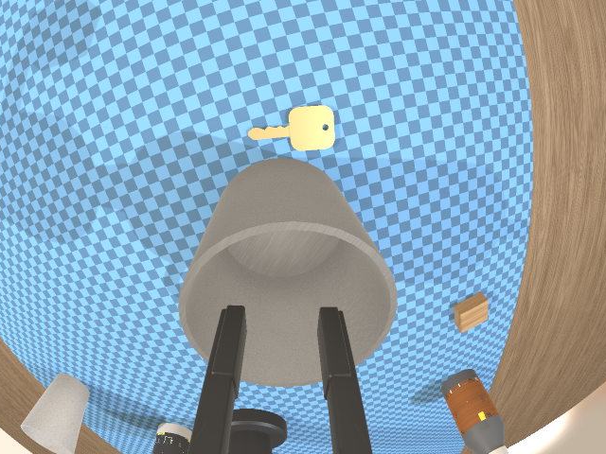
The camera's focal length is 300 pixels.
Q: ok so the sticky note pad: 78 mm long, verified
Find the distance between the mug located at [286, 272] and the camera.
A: 218 mm
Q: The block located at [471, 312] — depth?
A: 243 mm
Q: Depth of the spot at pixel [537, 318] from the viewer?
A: 1412 mm
